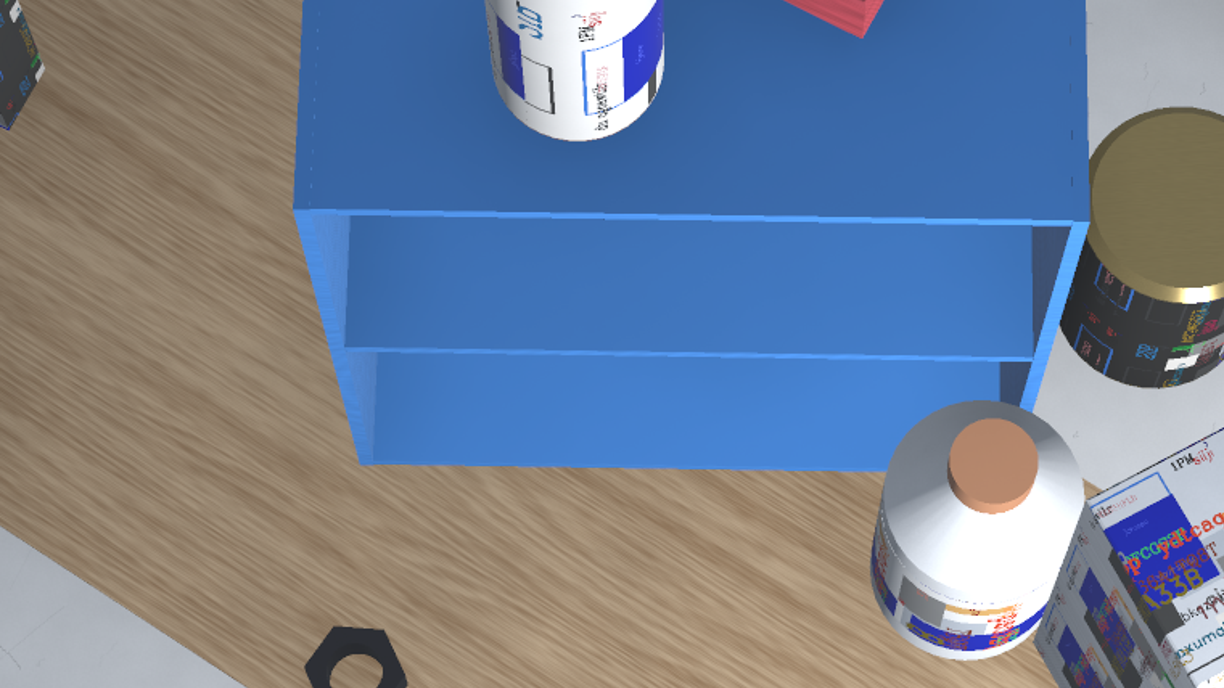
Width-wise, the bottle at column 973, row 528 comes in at 0.07 meters.
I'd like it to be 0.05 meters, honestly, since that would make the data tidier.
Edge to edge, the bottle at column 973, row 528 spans 0.07 meters.
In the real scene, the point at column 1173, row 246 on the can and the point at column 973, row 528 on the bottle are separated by 0.13 meters, point to point.
